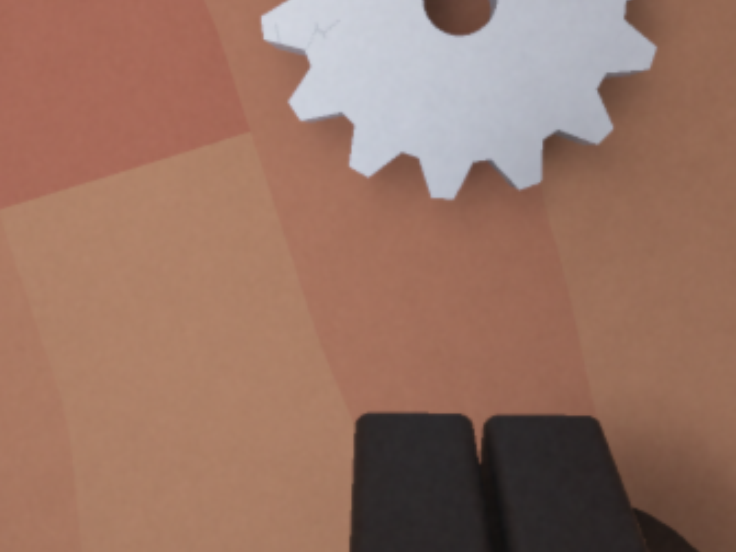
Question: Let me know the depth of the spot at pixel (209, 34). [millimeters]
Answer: 115 mm

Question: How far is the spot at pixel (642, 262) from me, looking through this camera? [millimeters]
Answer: 117 mm

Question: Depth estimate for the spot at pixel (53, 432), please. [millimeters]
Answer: 126 mm

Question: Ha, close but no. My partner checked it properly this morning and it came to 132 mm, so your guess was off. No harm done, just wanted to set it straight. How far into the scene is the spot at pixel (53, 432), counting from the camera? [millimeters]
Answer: 132 mm

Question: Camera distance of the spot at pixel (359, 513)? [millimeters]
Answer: 69 mm

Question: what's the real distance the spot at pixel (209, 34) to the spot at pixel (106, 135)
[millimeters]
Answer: 22 mm

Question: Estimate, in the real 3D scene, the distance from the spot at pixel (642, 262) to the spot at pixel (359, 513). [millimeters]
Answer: 72 mm

